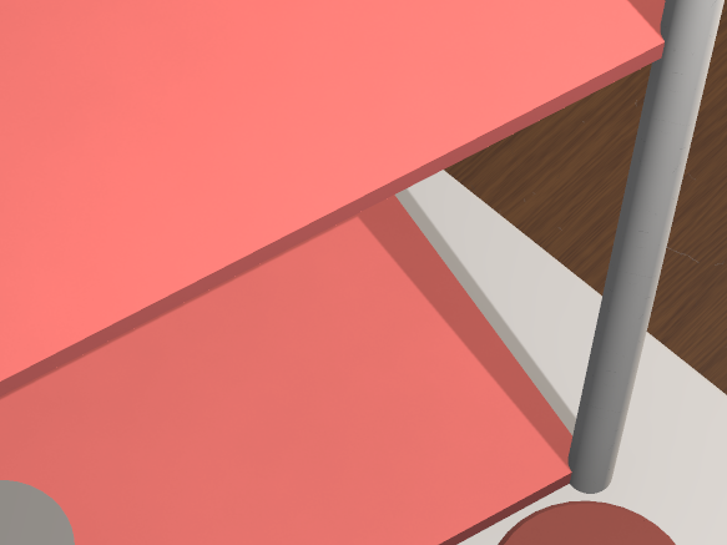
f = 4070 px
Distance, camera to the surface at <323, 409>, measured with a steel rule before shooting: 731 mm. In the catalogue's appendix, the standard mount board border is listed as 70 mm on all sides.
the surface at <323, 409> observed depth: 731 mm
